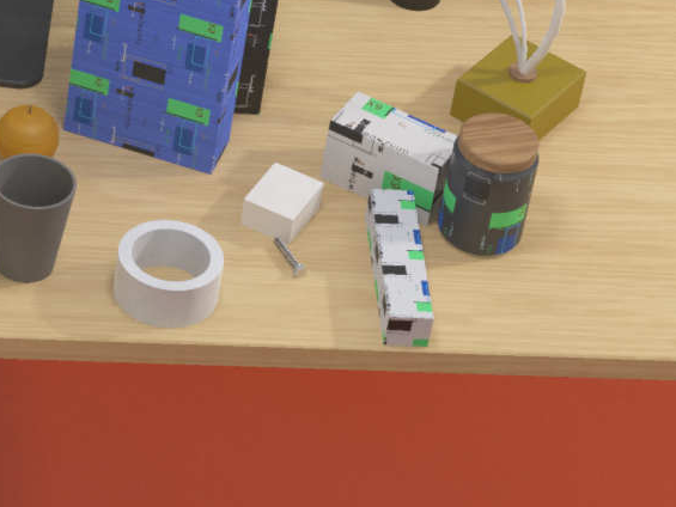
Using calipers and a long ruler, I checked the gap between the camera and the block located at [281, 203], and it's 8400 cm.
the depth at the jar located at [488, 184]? about 359 cm
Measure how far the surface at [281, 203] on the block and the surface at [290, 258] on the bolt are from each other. about 6 cm
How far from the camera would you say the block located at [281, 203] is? 8400 cm can't be right. It looks like about 362 cm.
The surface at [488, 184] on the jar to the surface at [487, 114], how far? about 8 cm
